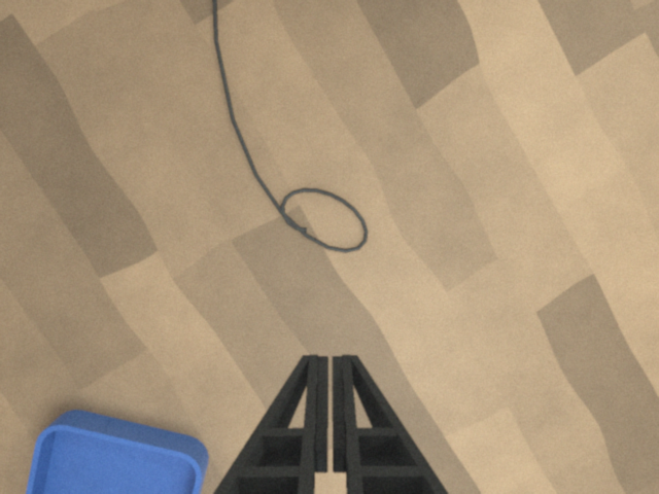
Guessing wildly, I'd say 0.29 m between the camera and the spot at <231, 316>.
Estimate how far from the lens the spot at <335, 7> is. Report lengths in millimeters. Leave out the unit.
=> 300
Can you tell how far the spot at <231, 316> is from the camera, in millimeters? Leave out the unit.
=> 328
